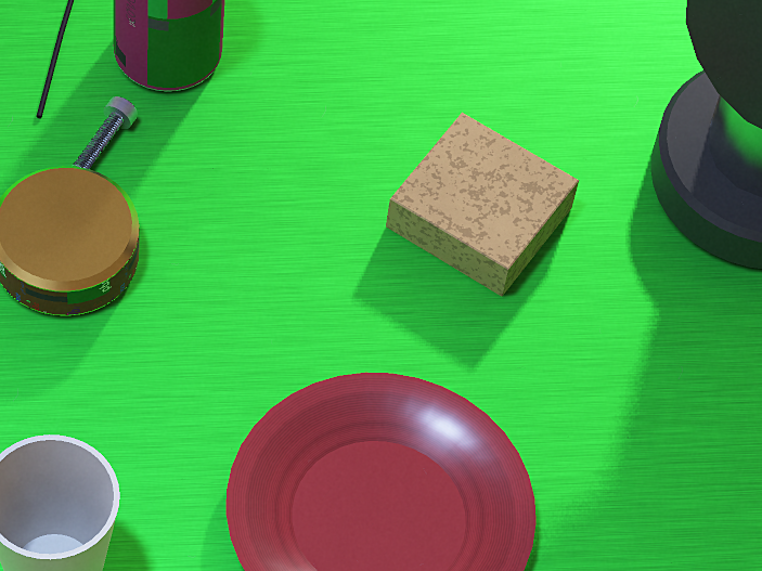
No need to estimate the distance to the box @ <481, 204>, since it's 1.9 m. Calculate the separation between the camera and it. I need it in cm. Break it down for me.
Distance ≈ 190.0 cm, as given
Answer: 190.0 cm
